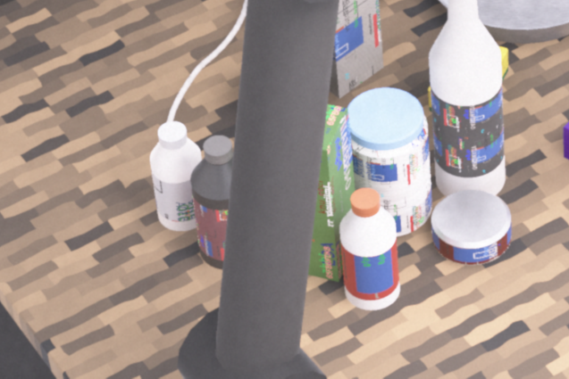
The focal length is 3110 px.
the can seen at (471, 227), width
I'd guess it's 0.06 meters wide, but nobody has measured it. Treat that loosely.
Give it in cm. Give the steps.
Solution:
Depth ≈ 330.7 cm
Endpoints: (431, 227), (510, 227)
Size in pixels = 510 − 431 = 79 px
Physical size = depth × size in pixels ÷ focal length = 330.7 × 79 ÷ 3110 = 8.4 cm
